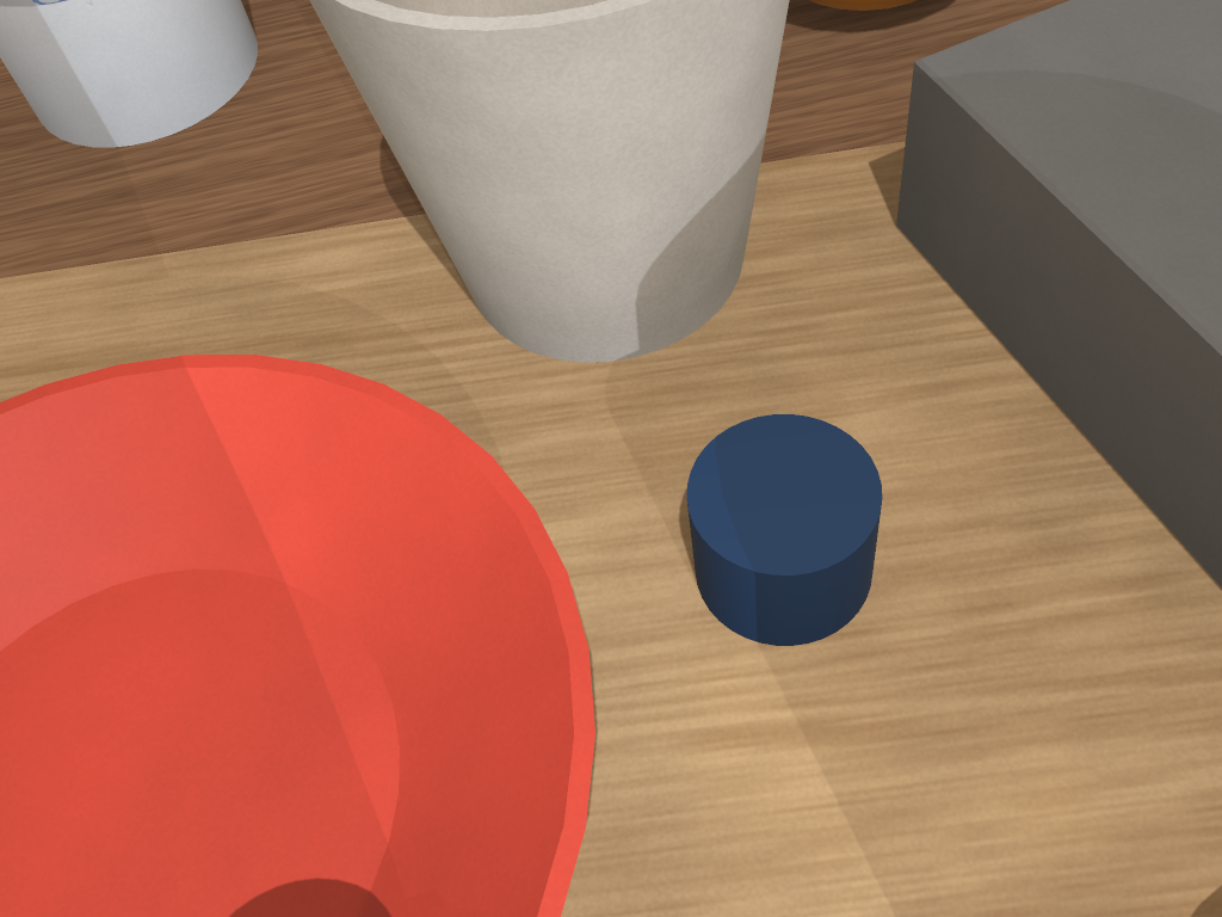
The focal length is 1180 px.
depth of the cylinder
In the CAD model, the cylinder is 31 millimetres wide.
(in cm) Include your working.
Physical size = 3.1 cm, as given
Edge pixels: (691, 530), (877, 530)
Apparent size = 877 − 691 = 186 px
Distance from the camera = focal length × physical size / apparent size = 1180 × 3.1 / 186 = 19.7 cm
